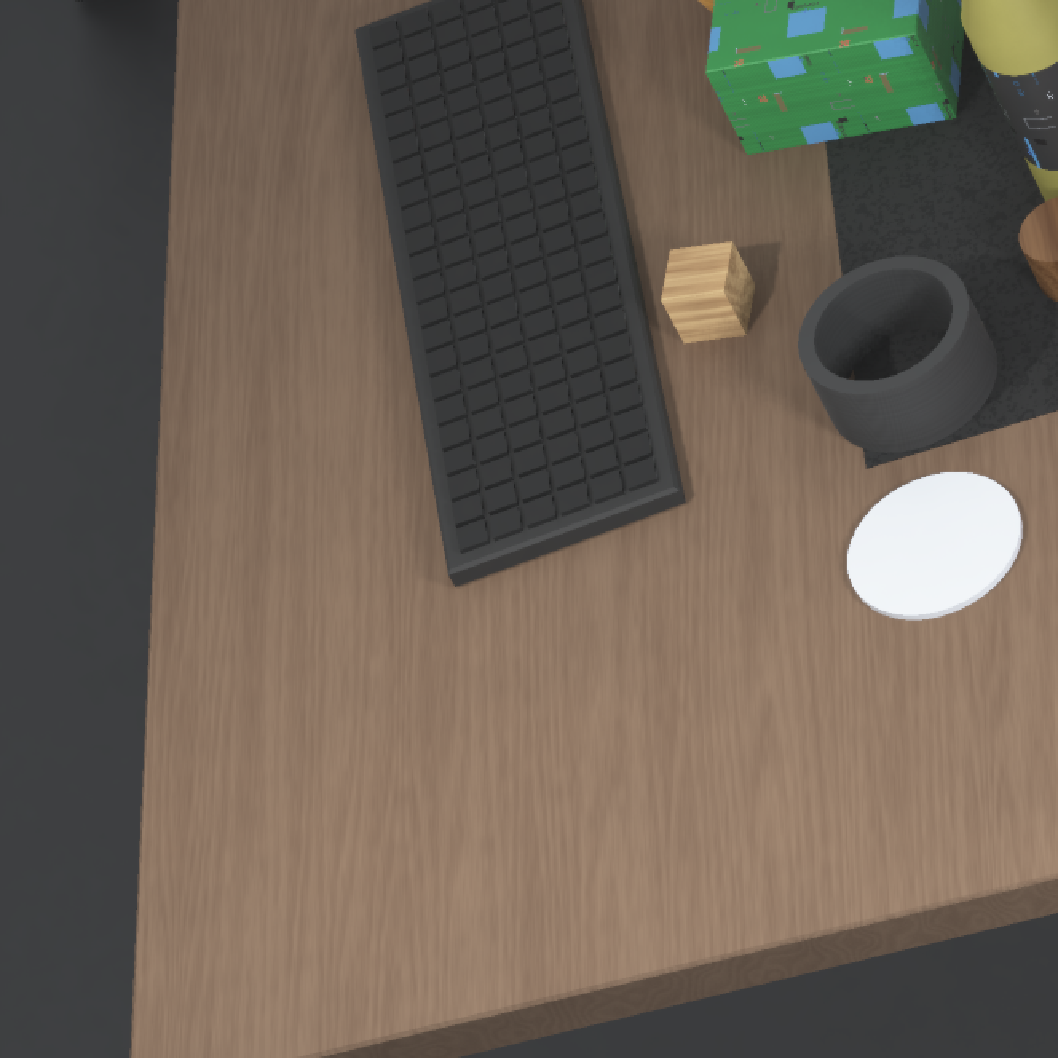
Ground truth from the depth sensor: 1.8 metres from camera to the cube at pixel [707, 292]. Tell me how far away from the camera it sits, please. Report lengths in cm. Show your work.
Depth = 180.0 cm (from the question)
No estimate is needed, so the answer is 180.0 cm.
